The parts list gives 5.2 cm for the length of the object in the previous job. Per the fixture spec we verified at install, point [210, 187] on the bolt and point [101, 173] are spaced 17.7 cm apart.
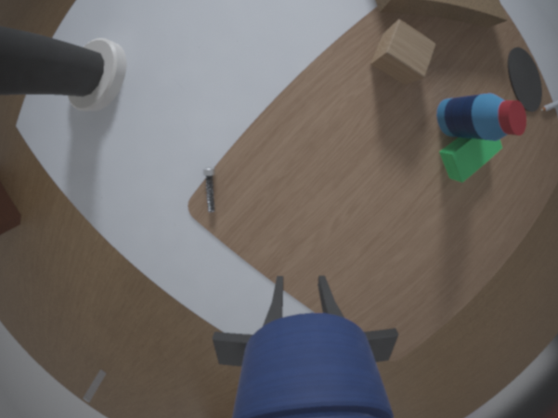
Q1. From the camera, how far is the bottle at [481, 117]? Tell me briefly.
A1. The camera is 16.8 cm from the bottle at [481, 117].

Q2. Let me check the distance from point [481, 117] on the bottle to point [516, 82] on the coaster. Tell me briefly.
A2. 22 cm

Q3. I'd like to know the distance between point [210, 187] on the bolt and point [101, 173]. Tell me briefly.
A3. I get 17.7 cm.

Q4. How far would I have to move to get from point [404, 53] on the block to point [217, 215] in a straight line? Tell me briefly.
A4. I get 28.2 cm.

